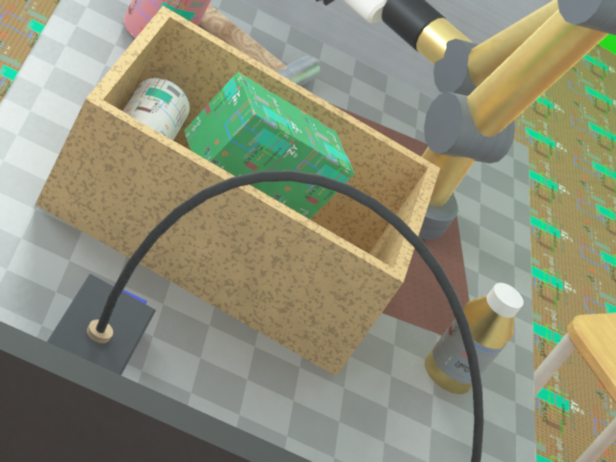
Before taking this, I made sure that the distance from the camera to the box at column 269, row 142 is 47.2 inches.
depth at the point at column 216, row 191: 35.4 inches
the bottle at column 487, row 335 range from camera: 49.5 inches
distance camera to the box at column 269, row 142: 47.2 inches
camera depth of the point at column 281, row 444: 45.1 inches
